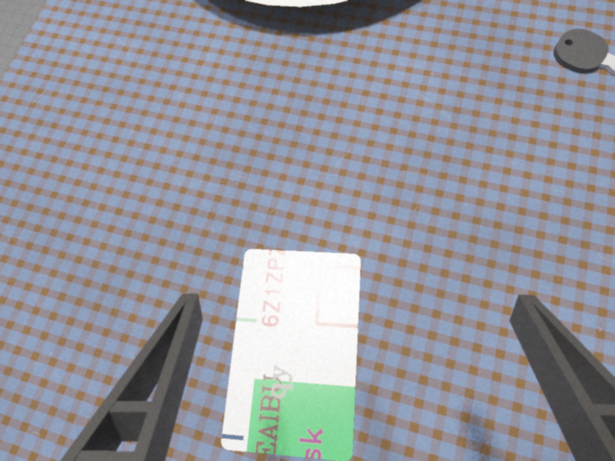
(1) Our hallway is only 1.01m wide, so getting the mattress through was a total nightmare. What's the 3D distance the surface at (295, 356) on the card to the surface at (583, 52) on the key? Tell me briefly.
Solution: 0.208m
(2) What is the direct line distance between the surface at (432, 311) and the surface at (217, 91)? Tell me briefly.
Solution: Roughly 0.159m in a straight line.
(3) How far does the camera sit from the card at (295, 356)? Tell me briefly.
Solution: 0.195m or so.
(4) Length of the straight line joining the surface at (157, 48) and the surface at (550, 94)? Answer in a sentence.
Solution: It comes to 0.213m.
